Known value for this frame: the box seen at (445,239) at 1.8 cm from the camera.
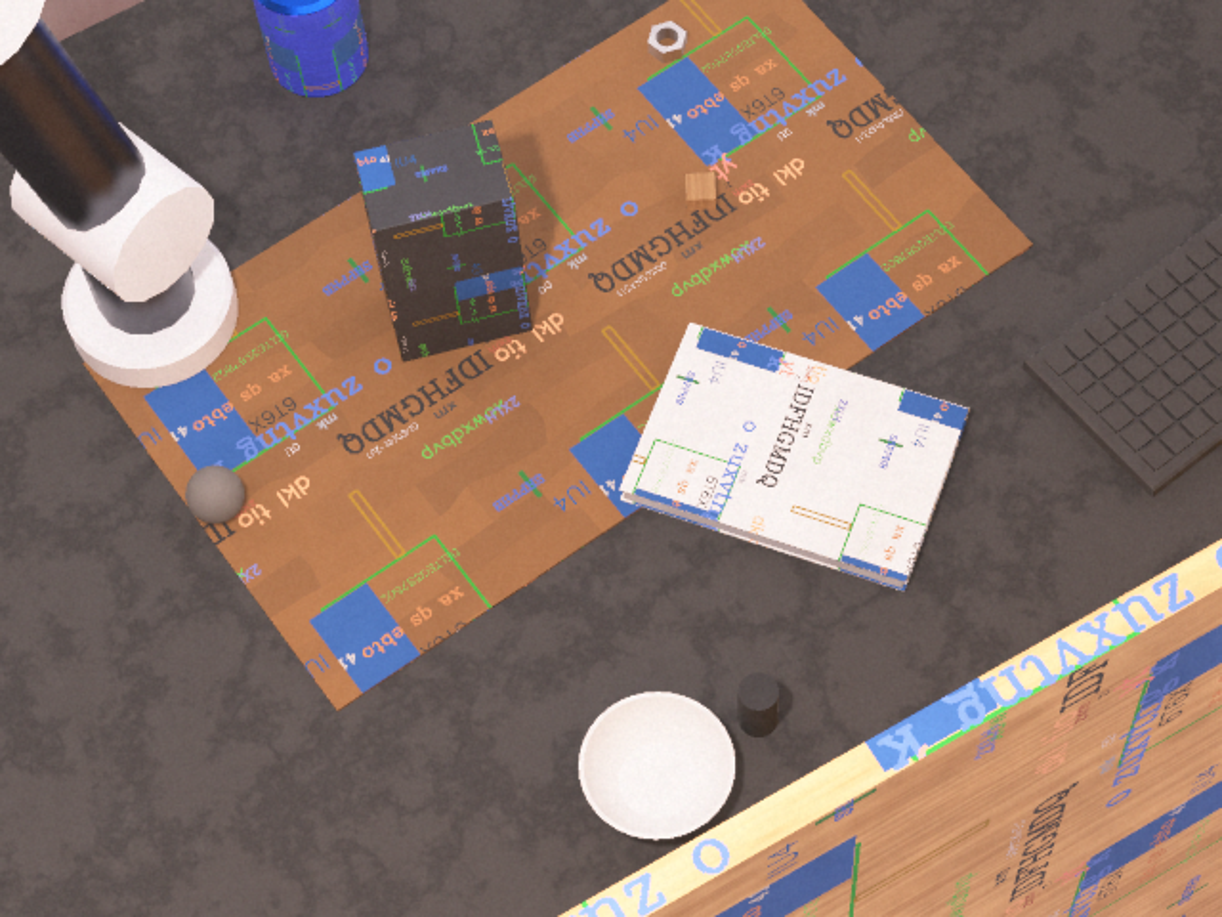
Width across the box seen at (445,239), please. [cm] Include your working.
1.8 cm can't be right, so I'll go by the picture.
Depth ≈ 182.6 cm
Opposite edges: (376, 257), (517, 223)
Span in pixels = √((517 − 376)² + (257 − 223)²) = 145 px
Focal length ≈ 2770 px
Real span = depth × span in pixels / focal length = 182.6 × 145 / 2770 = 9.6 cm
